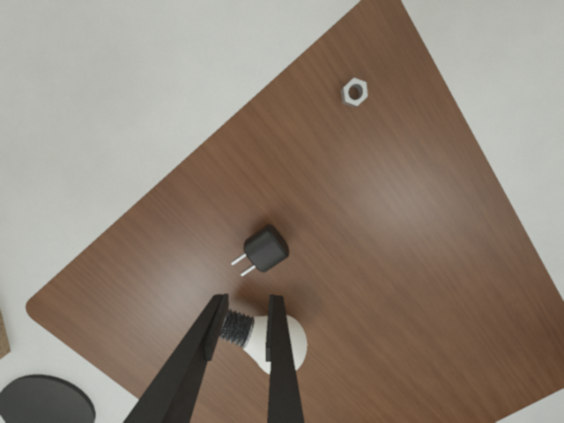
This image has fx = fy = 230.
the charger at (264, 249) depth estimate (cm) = 17.2
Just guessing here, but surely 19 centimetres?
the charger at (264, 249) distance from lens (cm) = 17.2
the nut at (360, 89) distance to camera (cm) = 16.5
